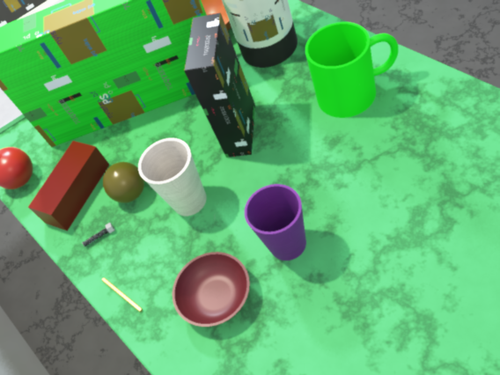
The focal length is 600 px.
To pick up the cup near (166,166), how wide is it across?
6.1 centimeters
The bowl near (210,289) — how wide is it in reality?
9.2 centimeters
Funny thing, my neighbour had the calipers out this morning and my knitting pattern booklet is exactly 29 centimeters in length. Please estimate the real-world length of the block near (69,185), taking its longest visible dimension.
12.9 centimeters
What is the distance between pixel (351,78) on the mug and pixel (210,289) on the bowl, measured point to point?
31.3 centimeters
